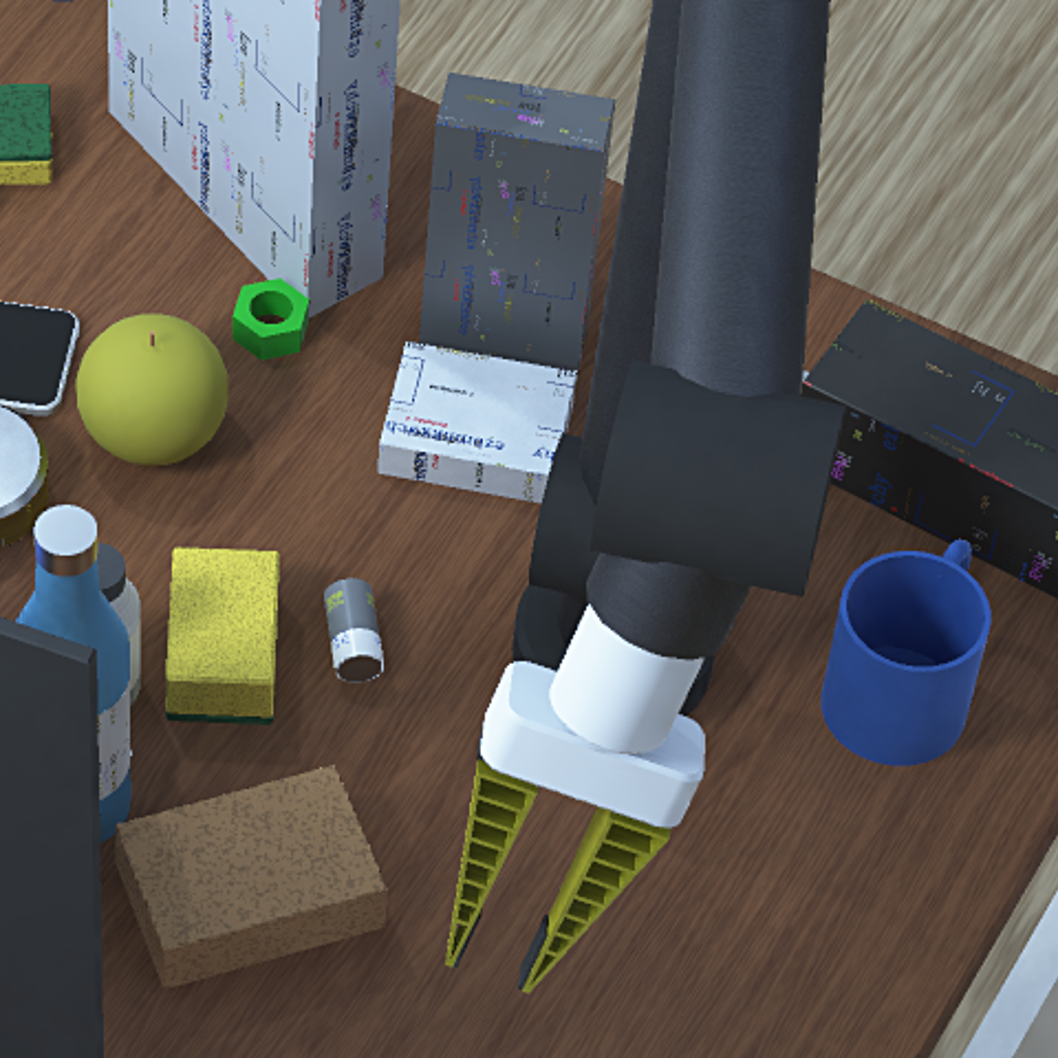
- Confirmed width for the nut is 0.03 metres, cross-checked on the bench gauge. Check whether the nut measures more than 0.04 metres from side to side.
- no
